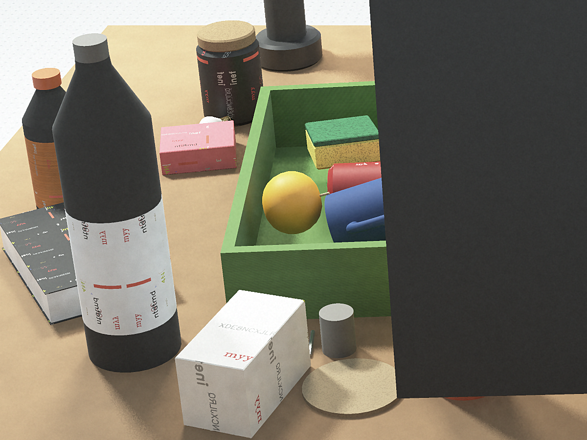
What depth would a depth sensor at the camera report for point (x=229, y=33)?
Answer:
roughly 2.07 meters
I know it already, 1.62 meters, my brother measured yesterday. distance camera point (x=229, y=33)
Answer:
1.62 meters
